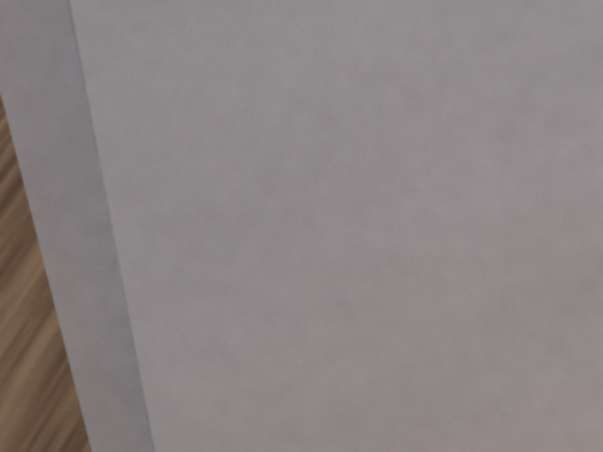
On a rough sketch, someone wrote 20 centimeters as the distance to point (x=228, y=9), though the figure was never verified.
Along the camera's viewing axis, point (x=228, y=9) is 25.5 centimeters out.
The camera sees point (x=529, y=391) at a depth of 37.6 centimeters.
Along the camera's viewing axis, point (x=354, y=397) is 36.2 centimeters out.
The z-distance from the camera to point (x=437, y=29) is 26.9 centimeters.
